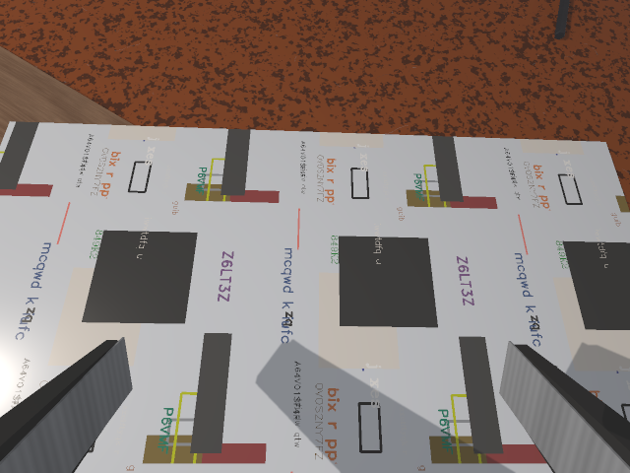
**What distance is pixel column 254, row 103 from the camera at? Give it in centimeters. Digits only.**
18.1

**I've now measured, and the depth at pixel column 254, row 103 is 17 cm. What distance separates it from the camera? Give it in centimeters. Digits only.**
17

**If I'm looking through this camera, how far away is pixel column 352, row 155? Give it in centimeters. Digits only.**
16

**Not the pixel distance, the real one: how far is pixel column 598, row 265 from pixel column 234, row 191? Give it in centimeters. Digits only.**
15.6

